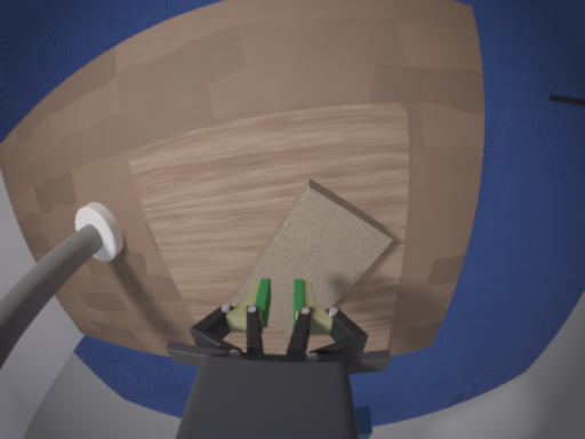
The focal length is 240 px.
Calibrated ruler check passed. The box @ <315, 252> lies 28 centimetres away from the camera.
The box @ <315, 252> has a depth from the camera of 28 centimetres.
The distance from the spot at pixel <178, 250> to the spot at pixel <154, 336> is 30.4 centimetres.
